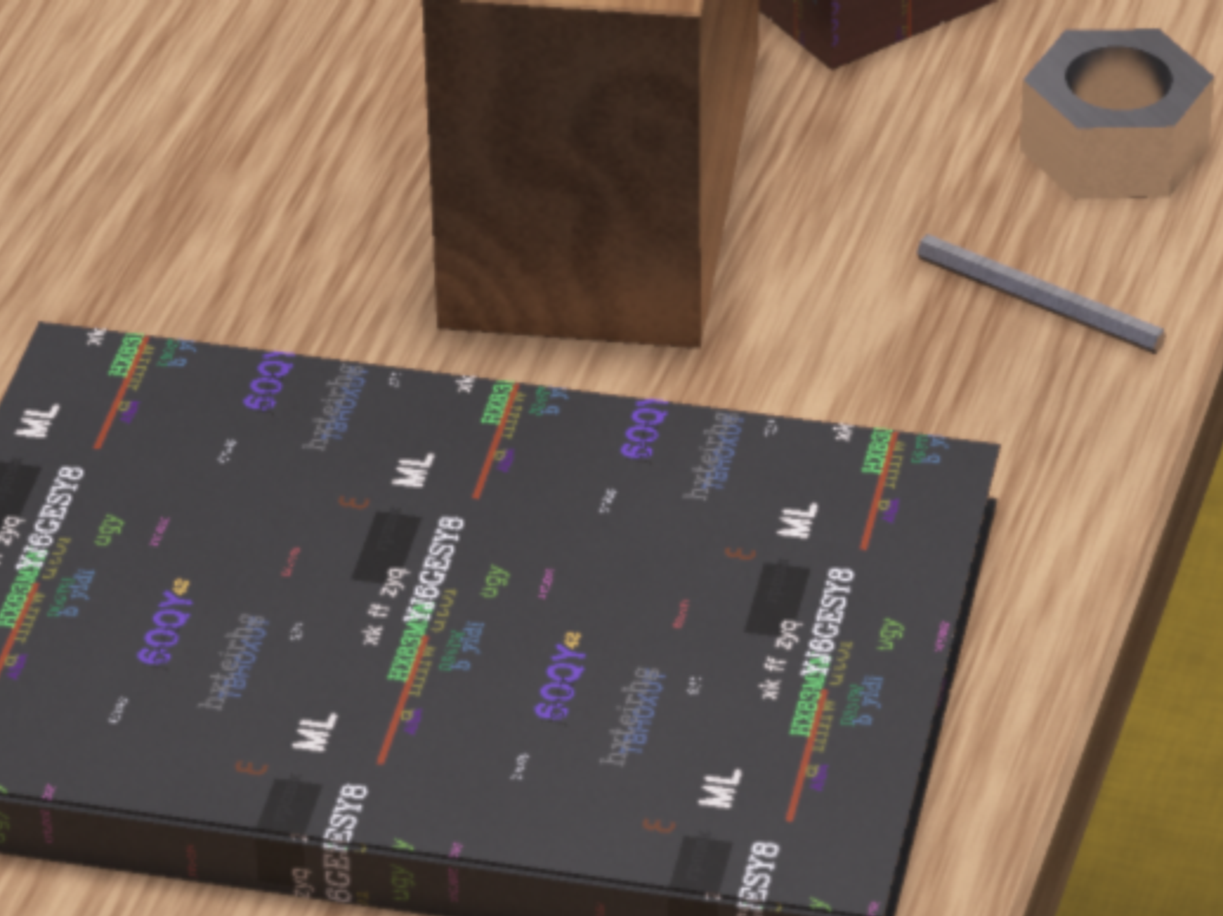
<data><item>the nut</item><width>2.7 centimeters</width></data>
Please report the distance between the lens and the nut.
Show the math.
Actual span ≈ 2.7 cm (from the question)
Endpoints: (1023, 113), (1210, 113)
Span in pixels = 1210 - 1023 = 187 px
Focal length ≈ 5150 px
Distance = focal length · actual span / span in pixels = 5150 · 2.7 / 187 = 74.4 cm
